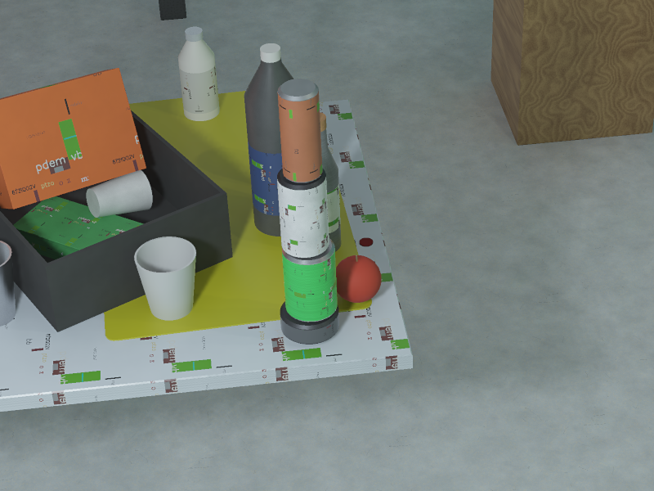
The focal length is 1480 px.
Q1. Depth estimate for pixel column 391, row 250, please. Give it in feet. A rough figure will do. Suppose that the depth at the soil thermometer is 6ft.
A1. roughly 11ft

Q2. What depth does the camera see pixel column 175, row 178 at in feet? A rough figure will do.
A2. roughly 8ft

